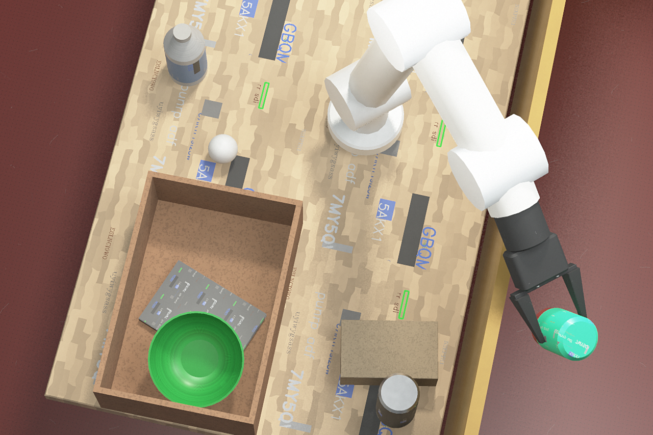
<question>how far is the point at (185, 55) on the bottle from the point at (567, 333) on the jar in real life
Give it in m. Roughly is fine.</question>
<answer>0.8 m</answer>
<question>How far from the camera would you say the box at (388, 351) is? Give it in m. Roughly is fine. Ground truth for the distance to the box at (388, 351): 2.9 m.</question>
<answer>2.9 m</answer>
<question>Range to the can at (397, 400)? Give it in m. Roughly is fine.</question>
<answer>2.8 m</answer>
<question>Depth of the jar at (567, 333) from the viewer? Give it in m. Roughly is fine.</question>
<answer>2.6 m</answer>
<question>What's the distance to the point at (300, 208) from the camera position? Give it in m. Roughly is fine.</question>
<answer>2.9 m</answer>
